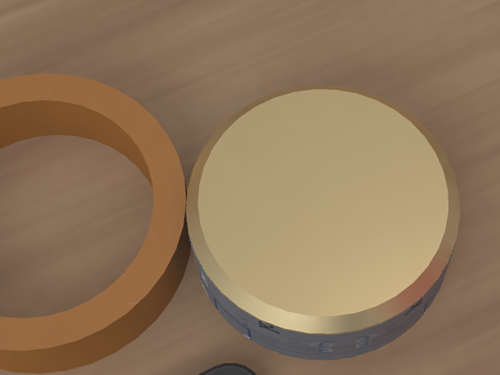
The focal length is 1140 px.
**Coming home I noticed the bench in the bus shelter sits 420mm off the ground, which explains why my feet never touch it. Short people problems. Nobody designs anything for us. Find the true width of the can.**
Approximately 84mm

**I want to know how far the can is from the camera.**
Approximately 346mm

